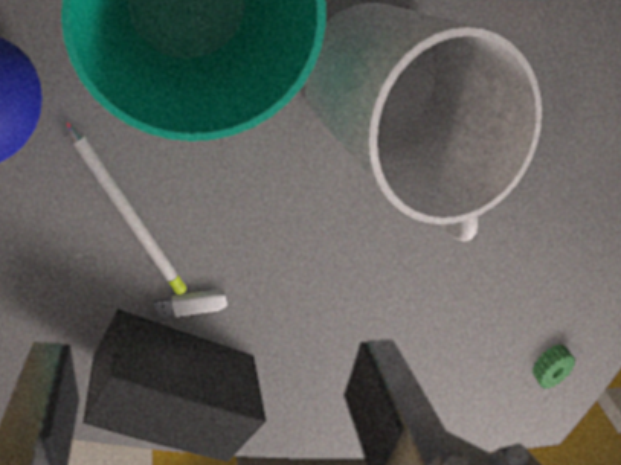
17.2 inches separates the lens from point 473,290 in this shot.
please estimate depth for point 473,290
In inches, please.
17.2 inches.
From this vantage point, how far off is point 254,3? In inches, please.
10 inches.
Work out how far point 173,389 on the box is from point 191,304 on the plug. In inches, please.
2.7 inches.
